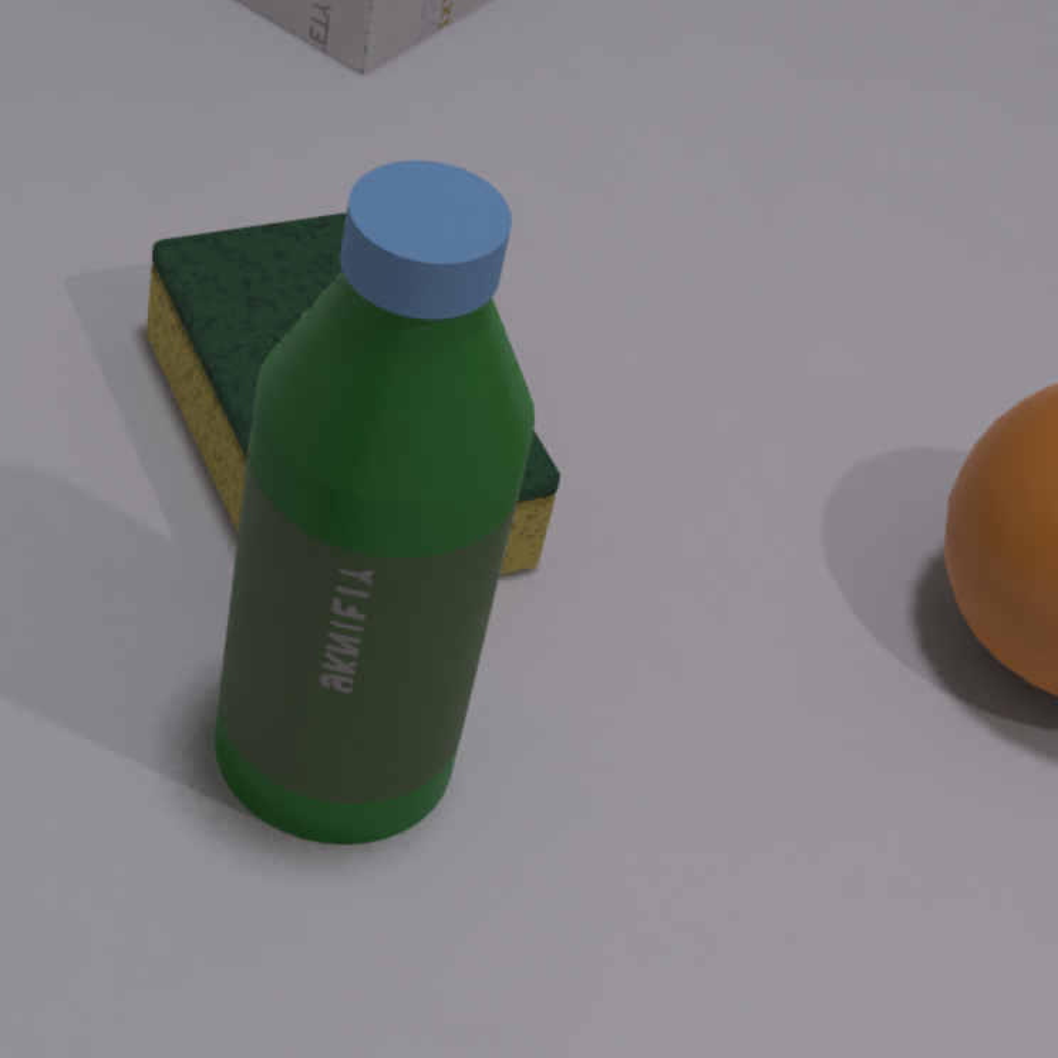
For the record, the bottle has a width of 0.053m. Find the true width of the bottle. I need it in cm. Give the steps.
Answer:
True size = 5.3 cm (as stated)
Answer: 5.3 cm
